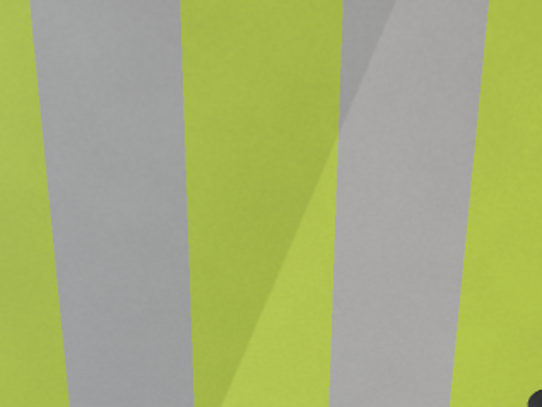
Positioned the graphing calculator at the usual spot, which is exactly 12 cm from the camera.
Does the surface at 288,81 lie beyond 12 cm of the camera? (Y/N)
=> Y.
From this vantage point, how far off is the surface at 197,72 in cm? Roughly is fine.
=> 17 cm.
